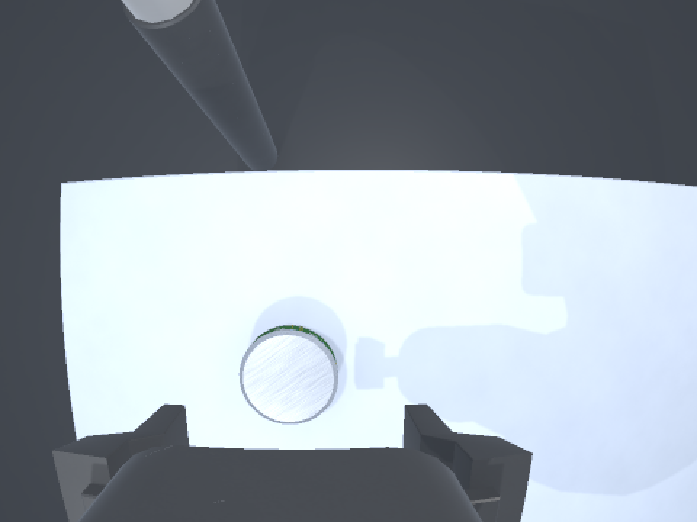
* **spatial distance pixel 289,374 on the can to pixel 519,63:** 125 centimetres
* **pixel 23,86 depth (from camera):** 114 centimetres
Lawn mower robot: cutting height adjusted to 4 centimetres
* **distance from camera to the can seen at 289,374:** 37 centimetres
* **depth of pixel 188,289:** 40 centimetres
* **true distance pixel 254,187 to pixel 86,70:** 116 centimetres
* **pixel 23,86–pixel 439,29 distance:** 133 centimetres
